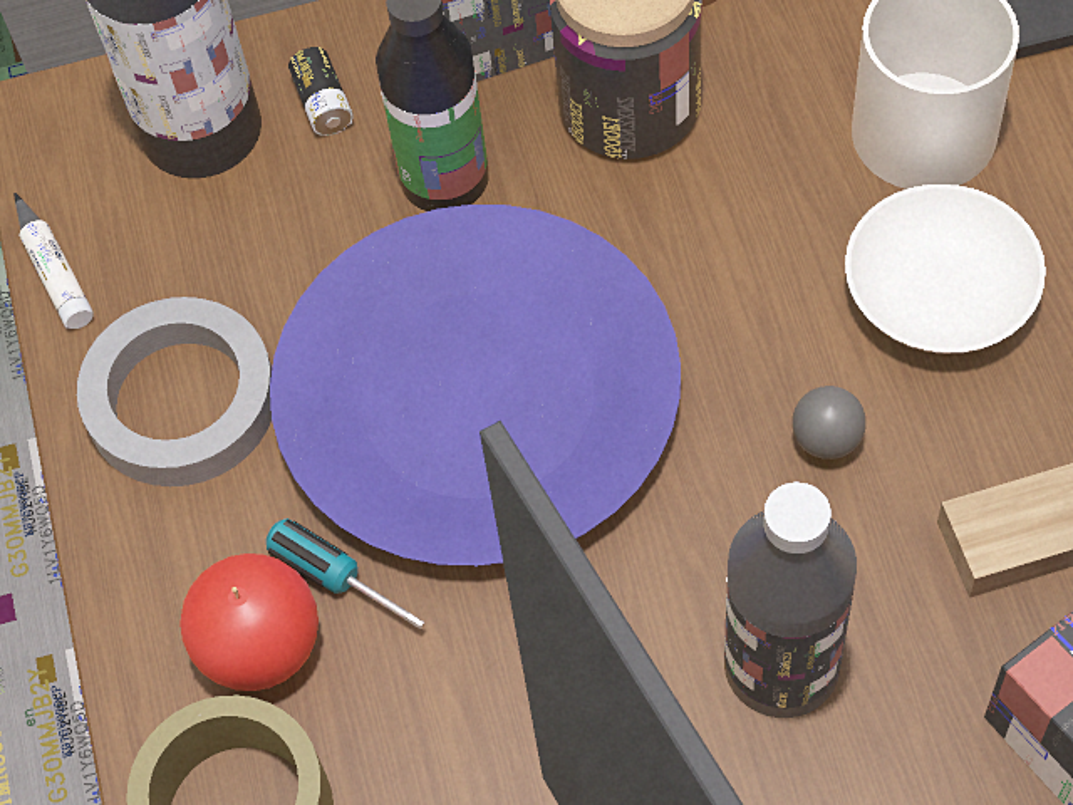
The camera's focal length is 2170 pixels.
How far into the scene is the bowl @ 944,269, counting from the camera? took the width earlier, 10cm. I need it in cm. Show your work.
Actual size = 10.0 cm (your figure)
Endpoints: (847, 269), (1043, 269)
Apparent size = 1043 - 847 = 196 px
Distance = focal length * actual size / apparent size = 2170 * 10.0 / 196 = 110.7 cm
